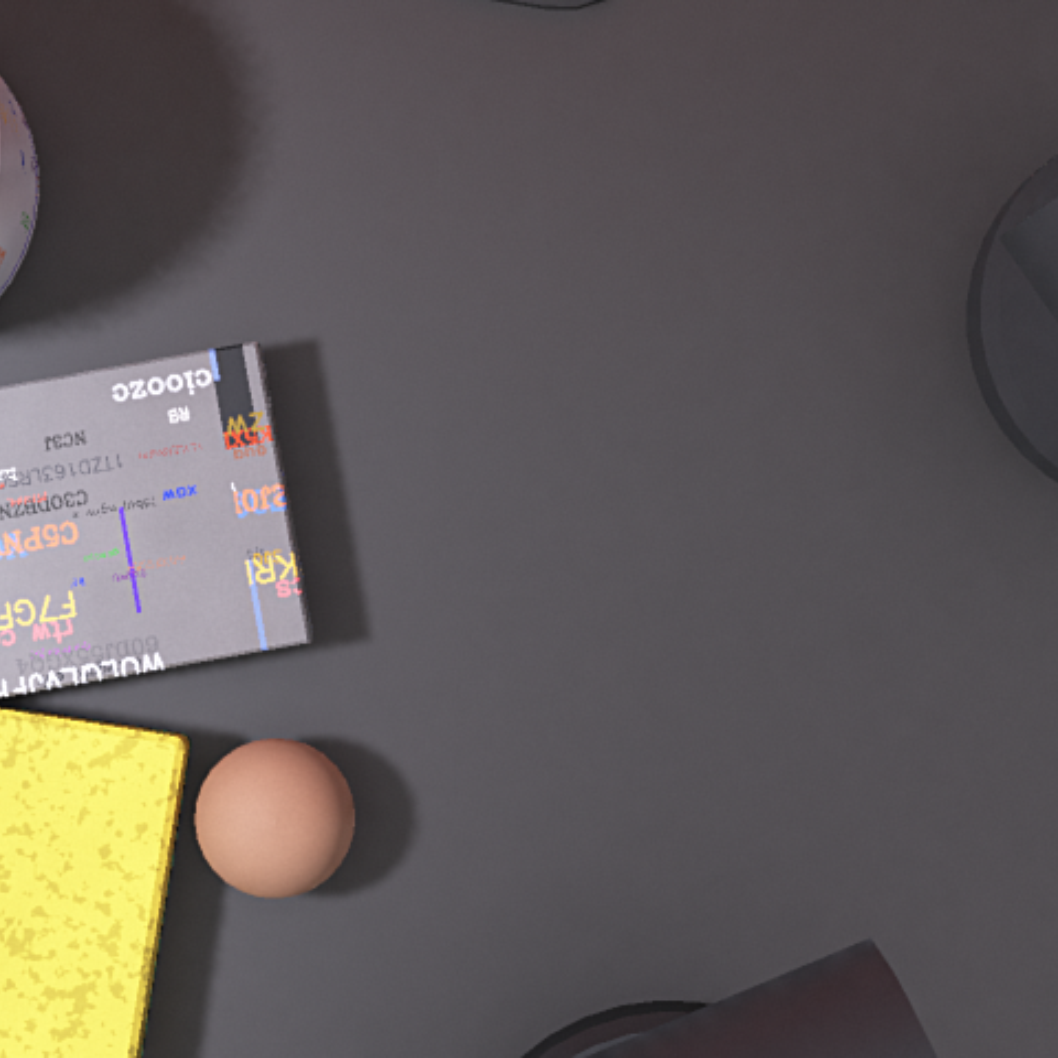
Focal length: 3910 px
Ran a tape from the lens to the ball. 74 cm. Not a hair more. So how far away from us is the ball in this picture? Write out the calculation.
Distance ≈ 74.0 cm (from the question)
No estimate is needed, so the answer is 74.0 cm.
